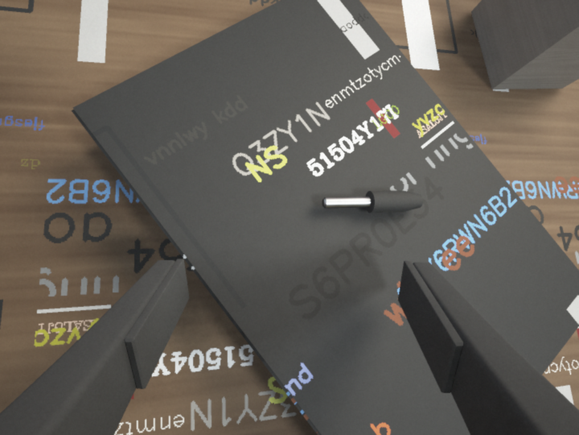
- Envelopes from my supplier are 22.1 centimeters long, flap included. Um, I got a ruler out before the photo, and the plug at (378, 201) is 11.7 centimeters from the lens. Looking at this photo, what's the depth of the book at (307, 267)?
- about 11.5 centimeters
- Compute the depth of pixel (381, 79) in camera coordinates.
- about 13.8 centimeters
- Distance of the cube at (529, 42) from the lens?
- about 16.1 centimeters
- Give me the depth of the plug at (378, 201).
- 11.7 centimeters
